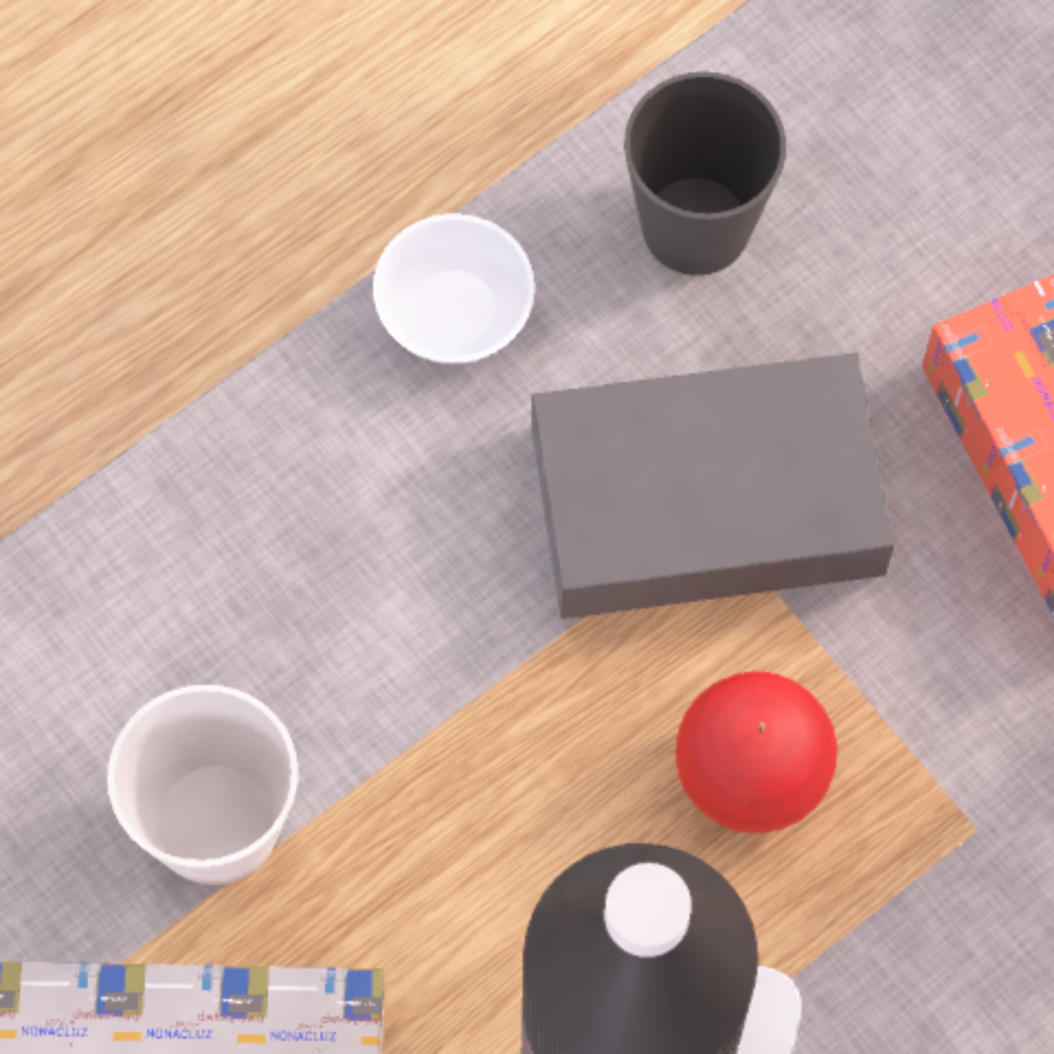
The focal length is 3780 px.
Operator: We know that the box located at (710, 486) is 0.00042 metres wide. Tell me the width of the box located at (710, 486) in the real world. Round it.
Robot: That 0.00042 metres doesn't fit this picture. I'd estimate 0.1 metres.
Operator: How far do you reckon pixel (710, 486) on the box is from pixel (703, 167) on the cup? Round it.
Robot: 0.2 metres
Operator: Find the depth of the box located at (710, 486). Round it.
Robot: 1.9 metres
